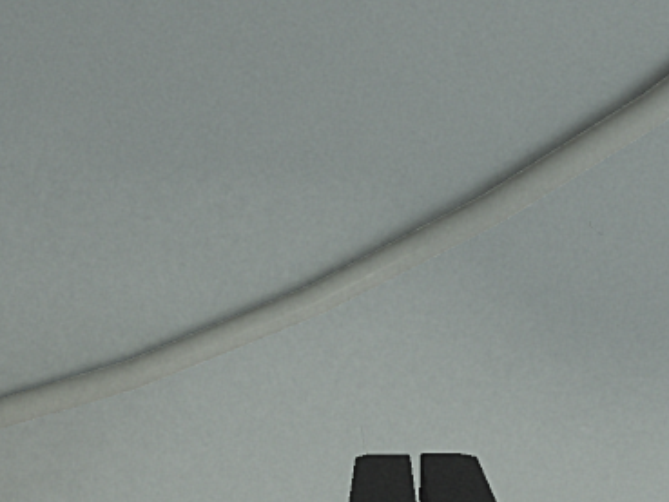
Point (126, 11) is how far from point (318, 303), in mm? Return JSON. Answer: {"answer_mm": 56}
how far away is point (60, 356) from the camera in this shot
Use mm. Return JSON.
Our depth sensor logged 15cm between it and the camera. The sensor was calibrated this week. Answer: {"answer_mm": 150}
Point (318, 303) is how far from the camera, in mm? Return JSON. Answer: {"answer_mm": 136}
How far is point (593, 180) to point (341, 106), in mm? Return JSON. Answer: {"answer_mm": 42}
